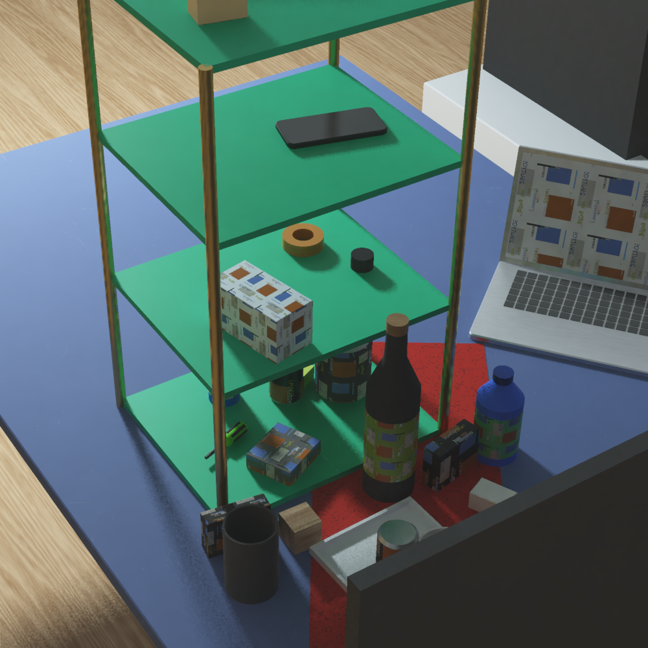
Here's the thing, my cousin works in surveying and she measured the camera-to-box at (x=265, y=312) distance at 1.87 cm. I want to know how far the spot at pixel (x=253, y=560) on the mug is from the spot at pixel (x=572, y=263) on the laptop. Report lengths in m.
~0.92 metres

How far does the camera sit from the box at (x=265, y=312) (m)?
That 1.87 cm doesn't fit this picture. I'd estimate 1.87 metres.

